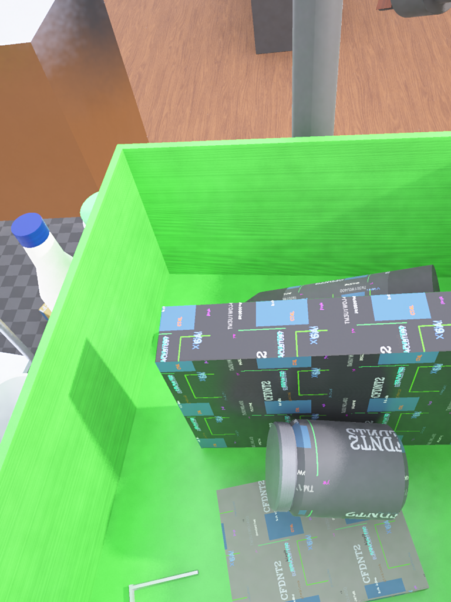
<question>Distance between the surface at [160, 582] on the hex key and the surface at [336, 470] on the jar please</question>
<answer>Around 21.4cm.</answer>
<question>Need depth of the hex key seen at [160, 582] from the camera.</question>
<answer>It's 47.4cm away.</answer>
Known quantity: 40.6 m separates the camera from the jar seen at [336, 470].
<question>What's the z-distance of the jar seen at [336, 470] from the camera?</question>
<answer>About 40.6cm, going by the photo. Is 40.6 m a typo?</answer>
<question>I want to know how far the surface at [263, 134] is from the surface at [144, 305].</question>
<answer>Looks like 186.6cm.</answer>
